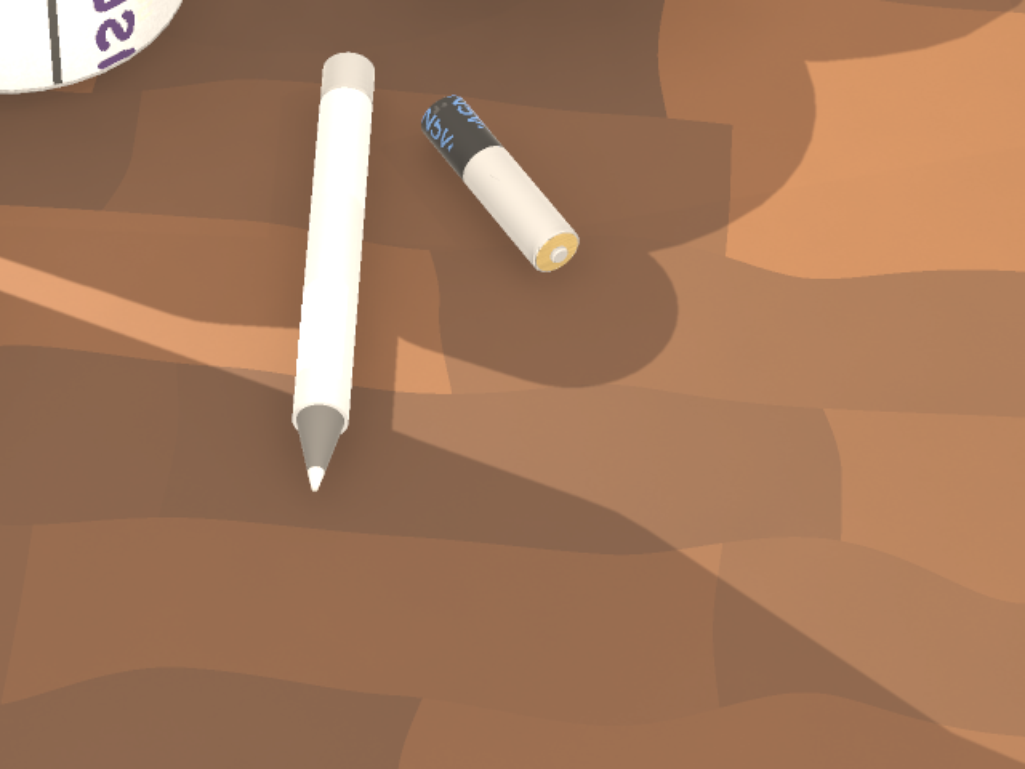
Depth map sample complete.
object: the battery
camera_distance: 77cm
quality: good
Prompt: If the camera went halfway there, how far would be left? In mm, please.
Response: 385 millimetres.

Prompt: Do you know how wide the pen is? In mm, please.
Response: 10 millimetres.

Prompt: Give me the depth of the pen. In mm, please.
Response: 755 millimetres.

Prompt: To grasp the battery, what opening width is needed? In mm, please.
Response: 10 millimetres.

